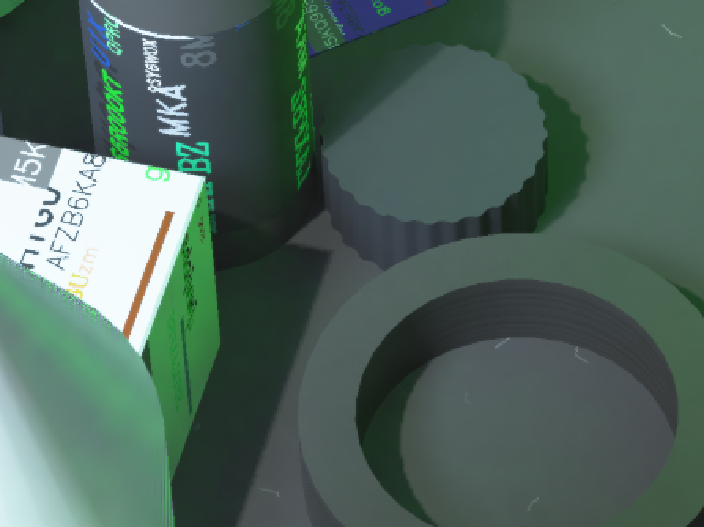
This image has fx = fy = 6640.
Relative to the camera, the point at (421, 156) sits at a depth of 1.6 m.
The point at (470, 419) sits 1.59 m from the camera.
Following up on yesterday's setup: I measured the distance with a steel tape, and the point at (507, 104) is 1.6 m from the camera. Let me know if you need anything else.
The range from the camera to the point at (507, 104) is 1.6 m.
